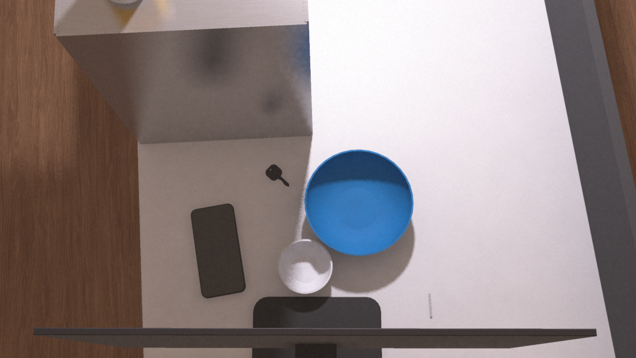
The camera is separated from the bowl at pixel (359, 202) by 128 centimetres.
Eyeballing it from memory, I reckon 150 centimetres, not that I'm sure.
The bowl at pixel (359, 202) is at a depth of 128 centimetres.
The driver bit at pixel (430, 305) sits 123 centimetres from the camera.
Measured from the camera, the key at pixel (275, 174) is 129 centimetres away.
